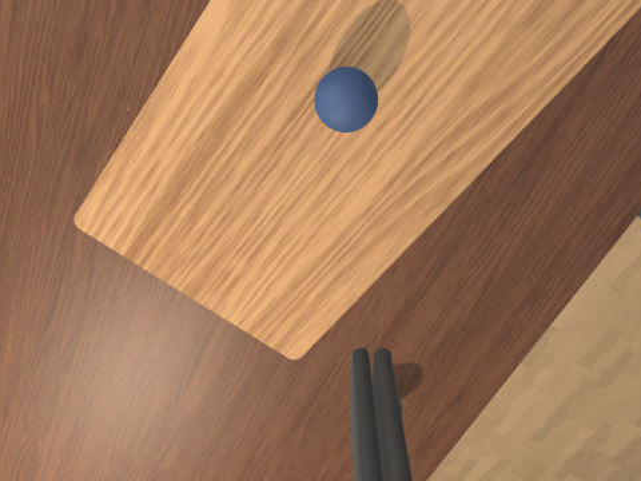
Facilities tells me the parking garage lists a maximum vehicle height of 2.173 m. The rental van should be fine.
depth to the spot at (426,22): 0.353 m
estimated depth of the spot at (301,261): 0.435 m
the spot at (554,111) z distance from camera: 0.382 m
